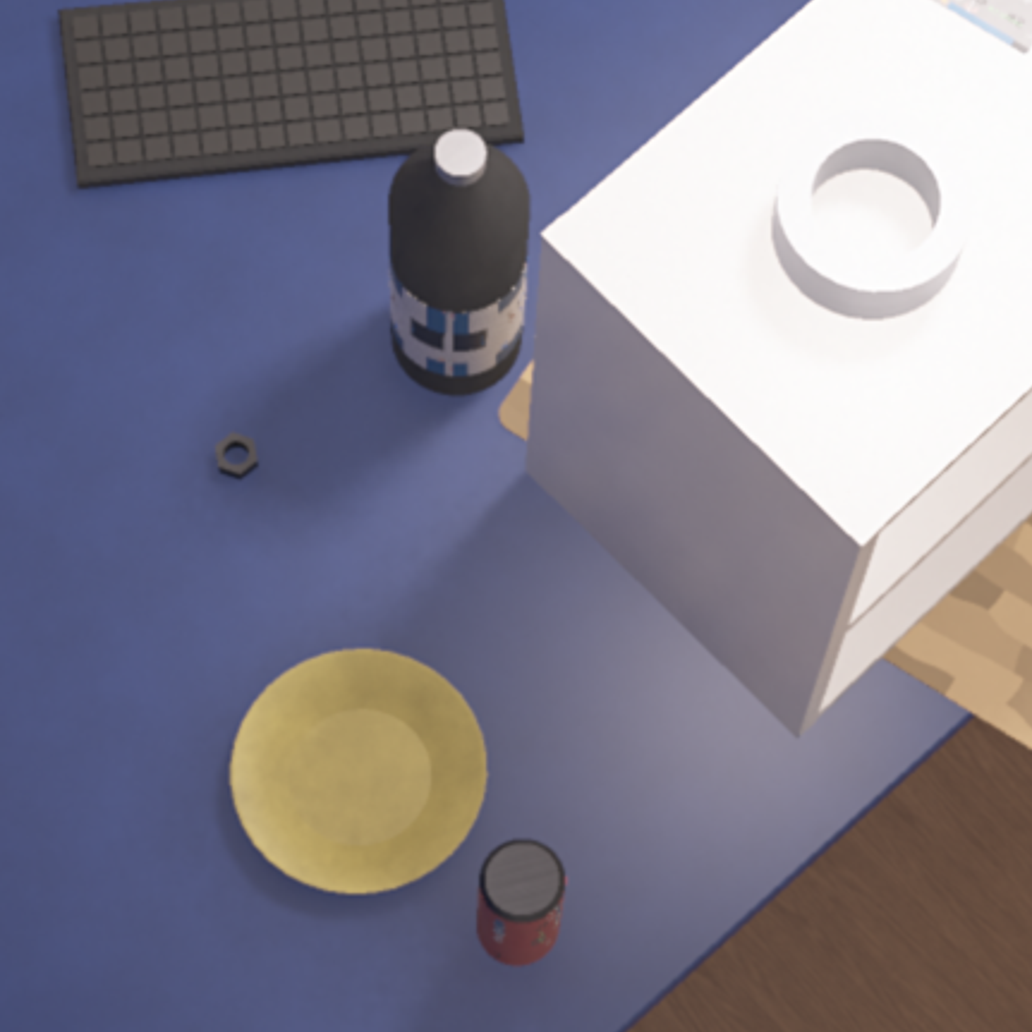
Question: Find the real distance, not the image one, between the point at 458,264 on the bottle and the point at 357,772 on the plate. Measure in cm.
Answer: roughly 36 cm

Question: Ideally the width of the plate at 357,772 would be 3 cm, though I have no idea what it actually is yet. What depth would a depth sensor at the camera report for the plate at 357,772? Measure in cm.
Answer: 260 cm, roughly.

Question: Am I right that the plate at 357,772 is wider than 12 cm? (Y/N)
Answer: Y

